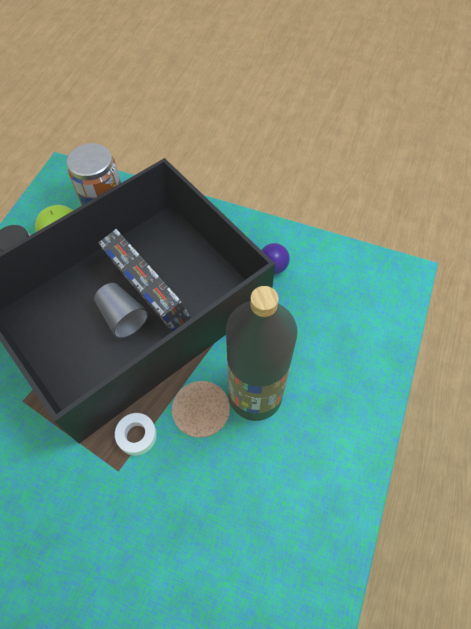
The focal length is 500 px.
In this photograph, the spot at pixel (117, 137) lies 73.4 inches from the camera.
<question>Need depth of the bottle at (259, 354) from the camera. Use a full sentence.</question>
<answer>The distance from the camera to the bottle at (259, 354) is 18.6 inches.</answer>
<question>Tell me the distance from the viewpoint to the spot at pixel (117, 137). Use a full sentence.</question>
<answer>Measured from the camera, the spot at pixel (117, 137) is 73.4 inches away.</answer>
